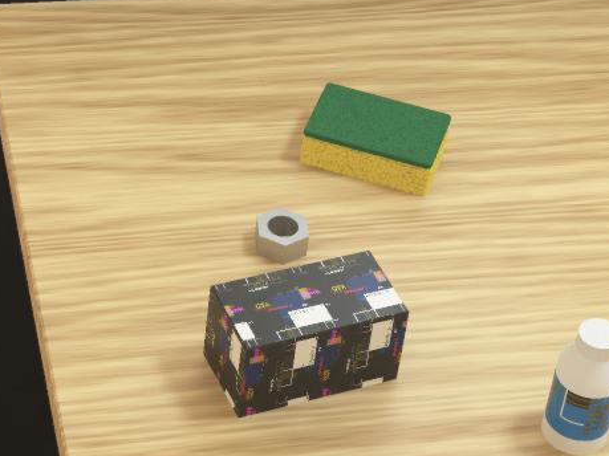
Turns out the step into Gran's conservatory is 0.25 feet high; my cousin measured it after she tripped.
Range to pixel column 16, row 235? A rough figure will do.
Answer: 7 feet
